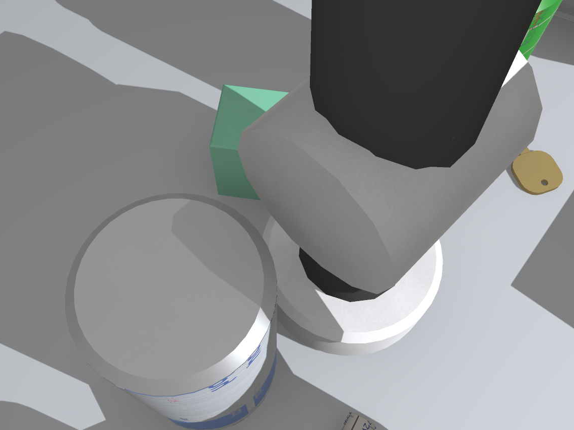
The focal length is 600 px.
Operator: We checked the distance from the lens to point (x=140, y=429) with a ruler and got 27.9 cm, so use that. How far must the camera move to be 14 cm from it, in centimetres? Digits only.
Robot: 13.9
